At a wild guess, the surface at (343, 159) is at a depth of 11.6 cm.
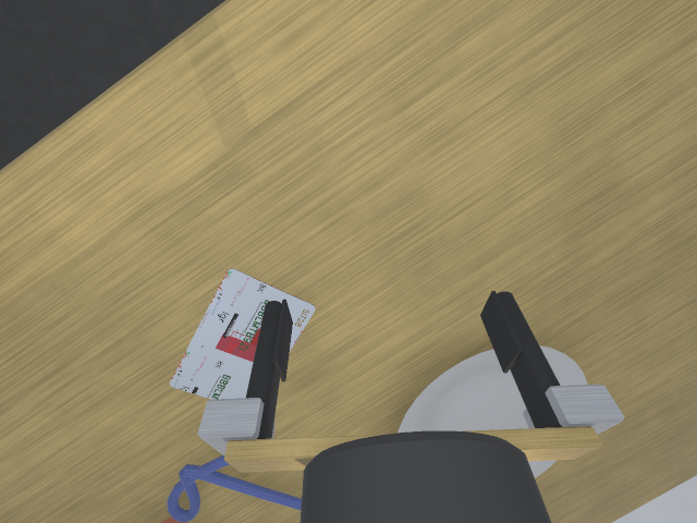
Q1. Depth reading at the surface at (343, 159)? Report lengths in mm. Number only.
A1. 152

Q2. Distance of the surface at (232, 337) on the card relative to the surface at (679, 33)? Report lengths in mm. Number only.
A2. 291

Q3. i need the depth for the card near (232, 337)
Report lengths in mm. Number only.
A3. 175

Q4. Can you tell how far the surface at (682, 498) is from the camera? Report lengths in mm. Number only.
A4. 443

